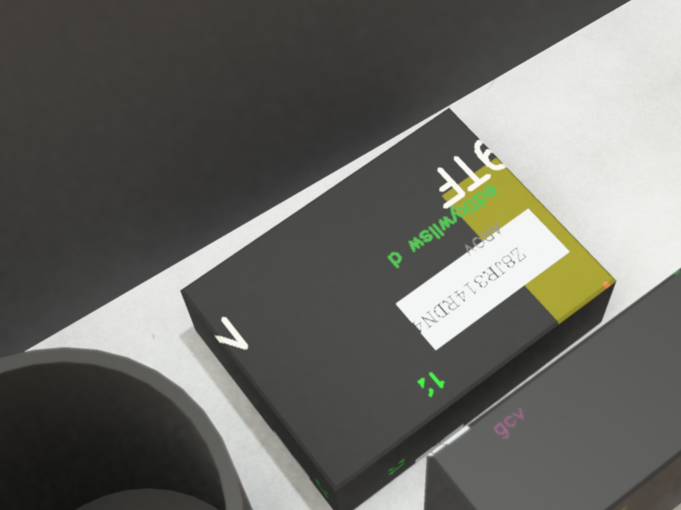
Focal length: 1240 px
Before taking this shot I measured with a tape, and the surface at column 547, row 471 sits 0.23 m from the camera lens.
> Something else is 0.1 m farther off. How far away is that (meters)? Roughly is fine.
0.33
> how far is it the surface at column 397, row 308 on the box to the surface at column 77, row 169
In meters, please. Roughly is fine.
0.09
